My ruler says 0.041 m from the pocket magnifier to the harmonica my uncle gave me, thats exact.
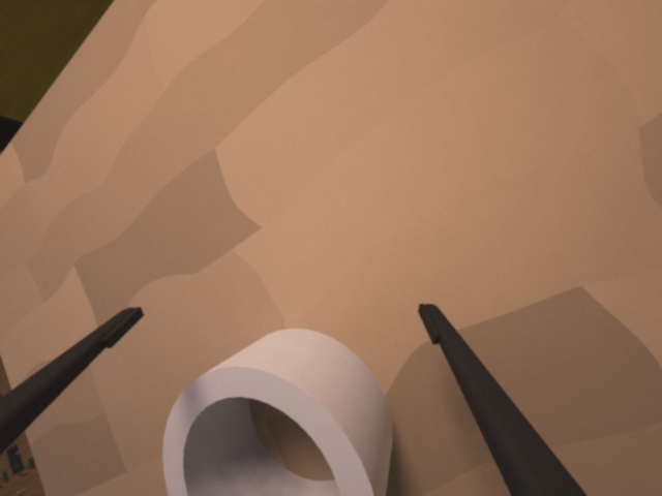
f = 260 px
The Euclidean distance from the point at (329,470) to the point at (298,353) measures 0.083 m.
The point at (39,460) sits 0.24 m from the camera.
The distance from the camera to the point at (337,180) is 0.139 m.
